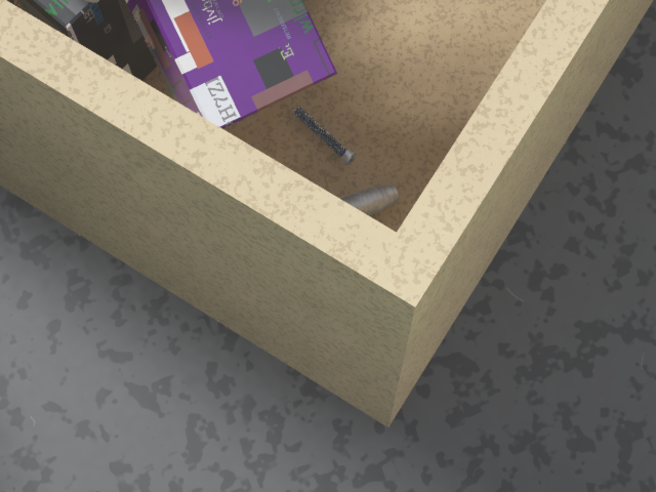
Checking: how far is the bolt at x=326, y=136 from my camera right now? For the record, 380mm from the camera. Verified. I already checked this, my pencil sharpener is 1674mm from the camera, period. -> 380mm
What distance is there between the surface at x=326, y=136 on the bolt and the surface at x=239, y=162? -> About 146mm
